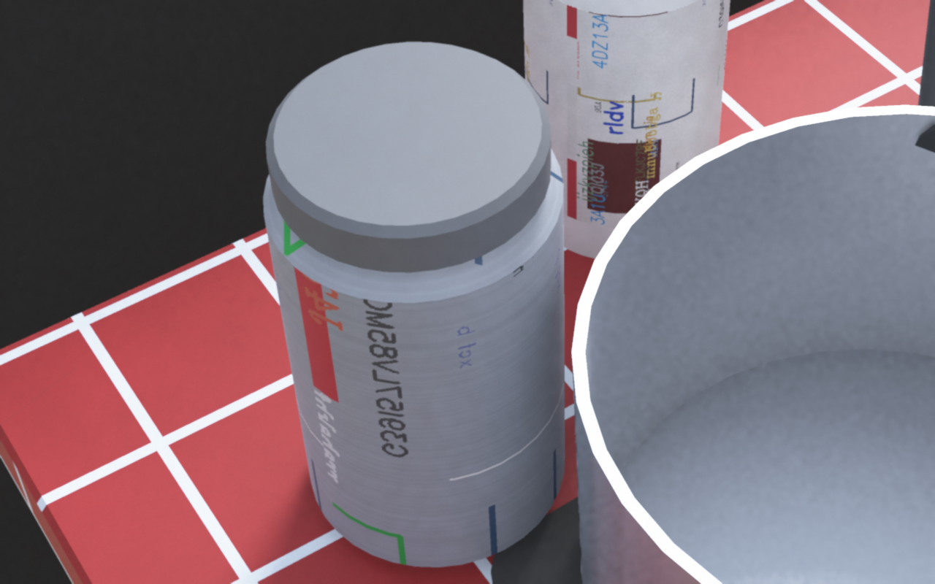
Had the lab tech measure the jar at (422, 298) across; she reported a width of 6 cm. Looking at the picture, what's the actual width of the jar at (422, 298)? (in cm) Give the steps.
Actual span ≈ 6.0 cm (your figure)
There's nothing to calculate: the width is 6.0 cm.
